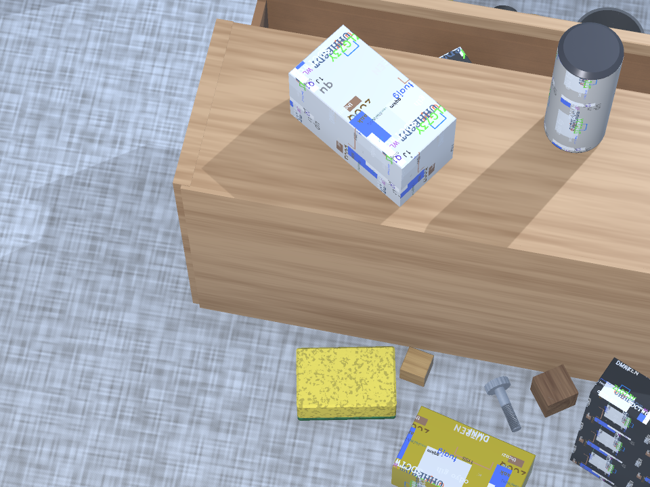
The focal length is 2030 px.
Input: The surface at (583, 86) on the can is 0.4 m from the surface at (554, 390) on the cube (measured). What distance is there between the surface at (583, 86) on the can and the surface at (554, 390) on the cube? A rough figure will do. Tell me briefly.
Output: Straight line: 0.4 m.
